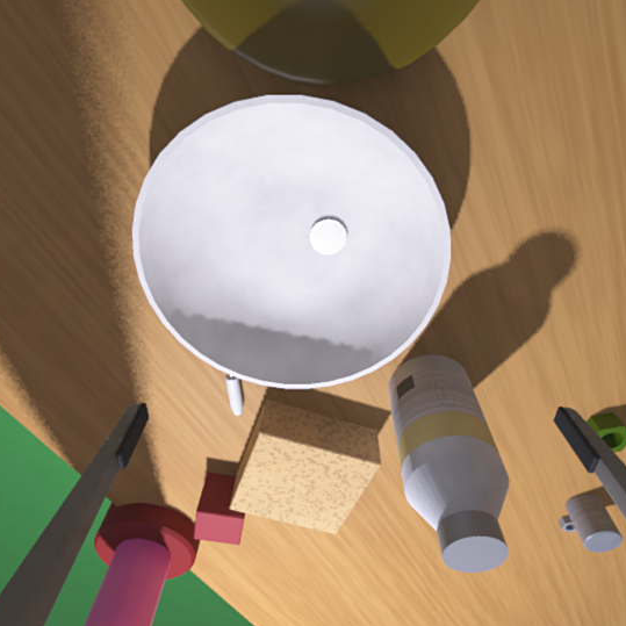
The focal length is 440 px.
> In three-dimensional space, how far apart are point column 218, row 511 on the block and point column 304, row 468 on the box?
82 millimetres
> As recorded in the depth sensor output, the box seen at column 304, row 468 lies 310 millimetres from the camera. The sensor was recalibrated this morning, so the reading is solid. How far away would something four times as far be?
1240 millimetres
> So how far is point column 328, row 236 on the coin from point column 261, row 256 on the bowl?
41 millimetres
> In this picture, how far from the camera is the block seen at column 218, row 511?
337 millimetres
